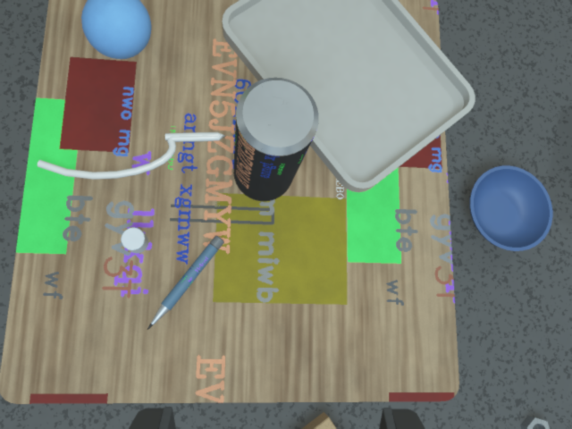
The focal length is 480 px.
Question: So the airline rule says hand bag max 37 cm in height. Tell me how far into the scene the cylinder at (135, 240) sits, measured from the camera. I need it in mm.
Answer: The camera is 386 mm from the cylinder at (135, 240).

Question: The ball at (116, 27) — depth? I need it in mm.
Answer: 390 mm or so.

